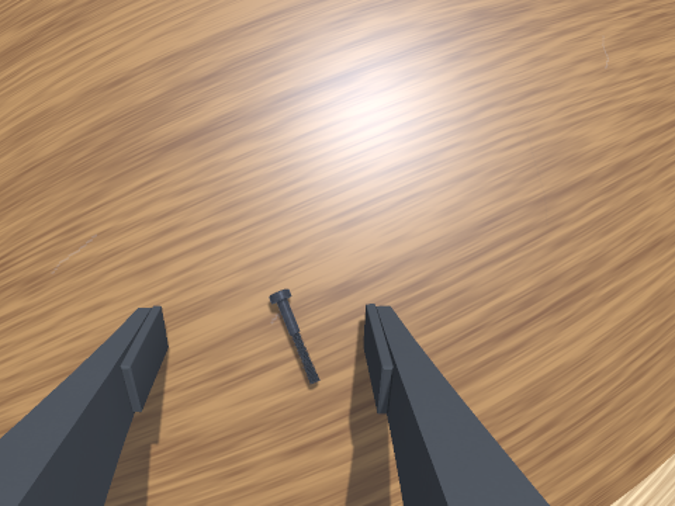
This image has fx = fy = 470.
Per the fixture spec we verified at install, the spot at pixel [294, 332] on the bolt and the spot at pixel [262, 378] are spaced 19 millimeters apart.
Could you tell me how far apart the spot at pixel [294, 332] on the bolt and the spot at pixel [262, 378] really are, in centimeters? 1.9
